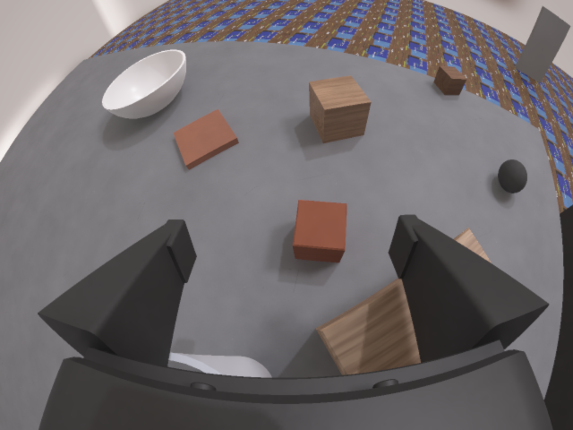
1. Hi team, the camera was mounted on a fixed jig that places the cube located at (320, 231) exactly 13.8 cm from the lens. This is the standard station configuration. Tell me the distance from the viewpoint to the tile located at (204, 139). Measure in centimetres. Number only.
20.7
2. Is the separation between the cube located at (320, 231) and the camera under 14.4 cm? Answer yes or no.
Yes
